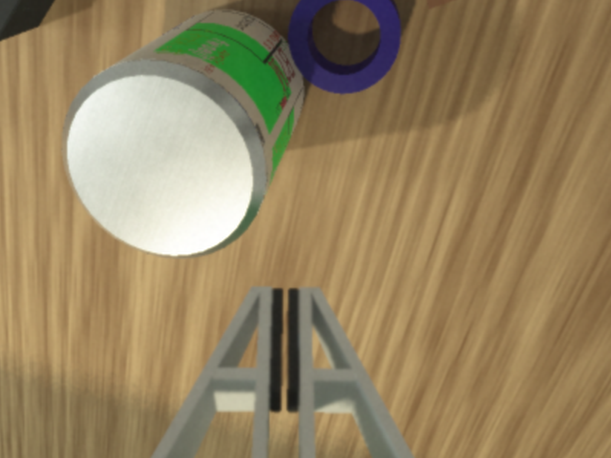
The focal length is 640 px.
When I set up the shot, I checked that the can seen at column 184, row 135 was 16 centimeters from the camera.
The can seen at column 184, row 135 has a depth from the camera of 16 centimeters.
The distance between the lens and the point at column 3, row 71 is 24.7 centimeters.
